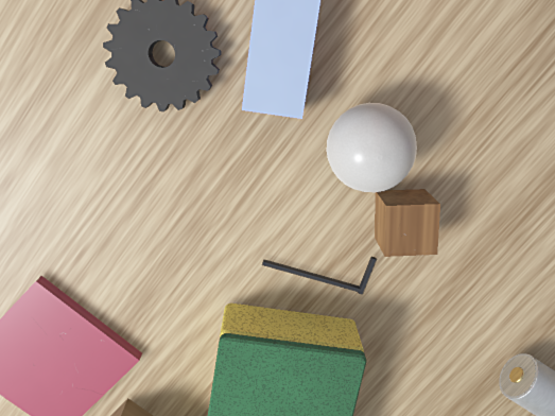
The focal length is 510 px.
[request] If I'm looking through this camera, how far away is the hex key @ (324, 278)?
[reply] around 26.7 cm
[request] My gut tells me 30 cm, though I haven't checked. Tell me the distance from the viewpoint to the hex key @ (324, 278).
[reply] around 26.7 cm
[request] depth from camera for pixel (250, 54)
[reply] around 21.3 cm
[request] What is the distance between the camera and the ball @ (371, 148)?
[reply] around 20.9 cm
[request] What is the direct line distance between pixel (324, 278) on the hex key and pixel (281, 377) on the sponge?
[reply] around 5.3 cm
